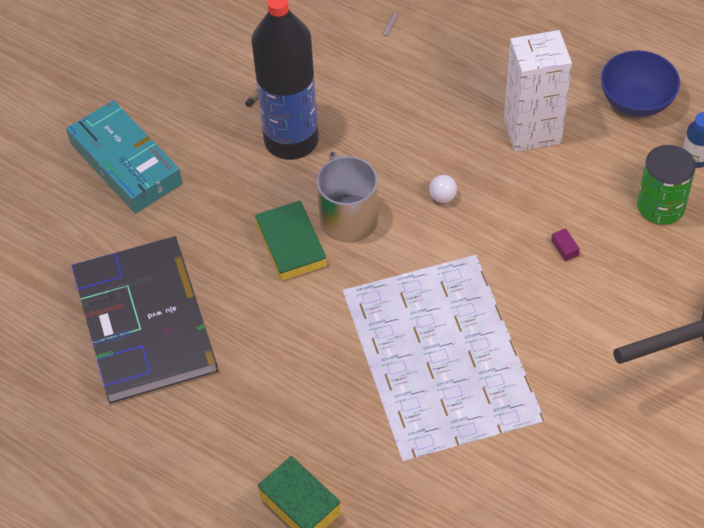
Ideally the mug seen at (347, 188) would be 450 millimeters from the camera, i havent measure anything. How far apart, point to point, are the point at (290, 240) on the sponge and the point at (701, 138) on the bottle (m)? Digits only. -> 0.65
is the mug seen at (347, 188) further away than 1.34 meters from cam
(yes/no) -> yes
